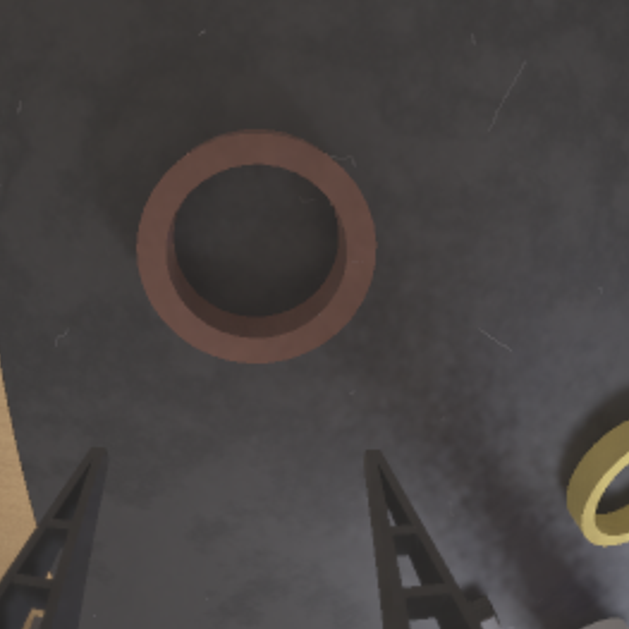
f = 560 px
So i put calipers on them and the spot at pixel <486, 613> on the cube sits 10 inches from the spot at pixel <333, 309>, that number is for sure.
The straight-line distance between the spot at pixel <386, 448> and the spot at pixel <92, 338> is 6.1 inches.
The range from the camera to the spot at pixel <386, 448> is 11.1 inches.
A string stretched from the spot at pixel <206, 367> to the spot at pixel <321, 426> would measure 2.5 inches.
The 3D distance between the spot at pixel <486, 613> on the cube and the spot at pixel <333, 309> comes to 10 inches.
